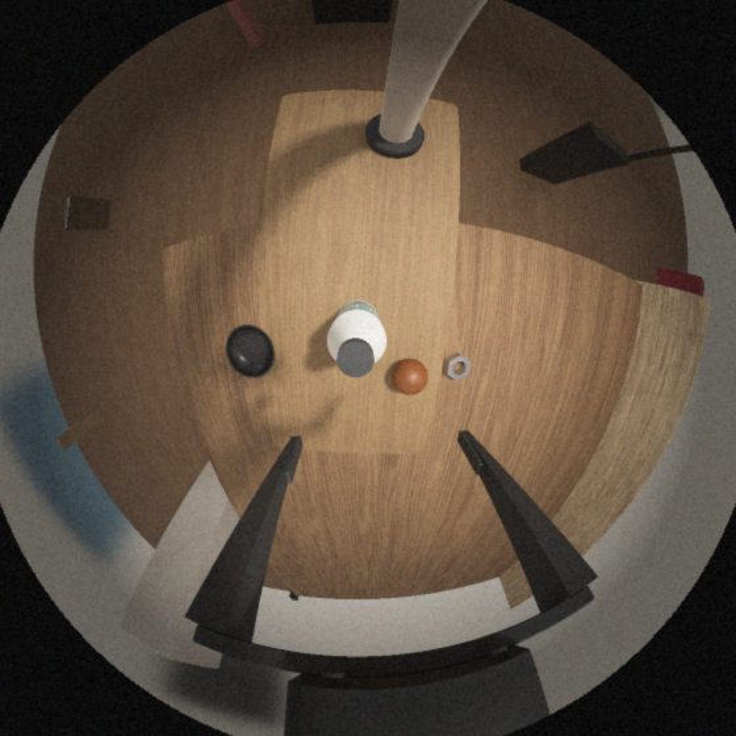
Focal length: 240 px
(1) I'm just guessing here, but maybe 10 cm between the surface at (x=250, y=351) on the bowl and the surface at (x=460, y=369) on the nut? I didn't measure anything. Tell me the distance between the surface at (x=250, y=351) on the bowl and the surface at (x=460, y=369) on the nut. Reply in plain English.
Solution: In the real scene, the surface at (x=250, y=351) on the bowl and the surface at (x=460, y=369) on the nut are separated by 35.7 cm, point to point.
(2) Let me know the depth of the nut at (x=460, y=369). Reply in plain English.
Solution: The nut at (x=460, y=369) is at a depth of 39.6 cm.
